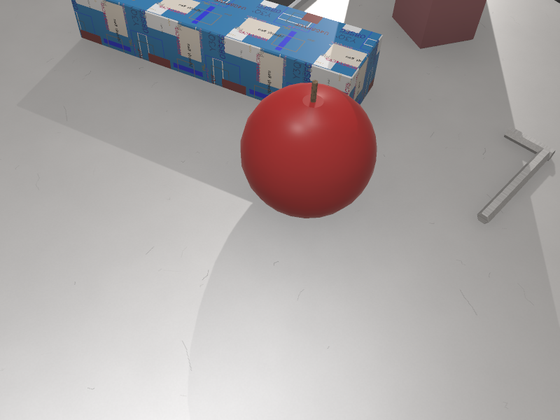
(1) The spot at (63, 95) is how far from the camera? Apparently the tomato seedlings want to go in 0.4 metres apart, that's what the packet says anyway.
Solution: 0.329 metres
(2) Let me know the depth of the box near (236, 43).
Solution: 0.309 metres
